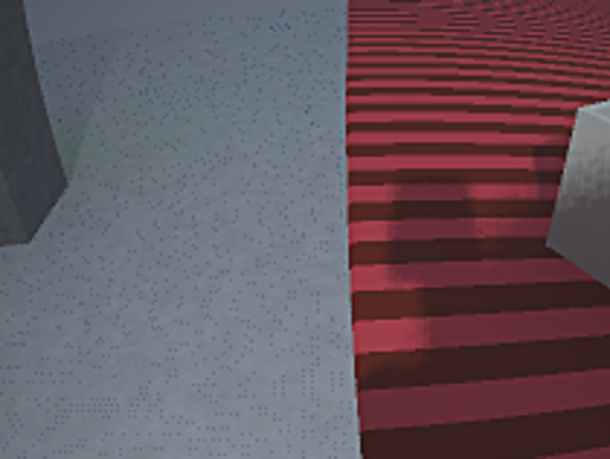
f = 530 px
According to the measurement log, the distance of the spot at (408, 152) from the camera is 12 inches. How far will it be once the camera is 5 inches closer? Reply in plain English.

It works out to 7 inches.

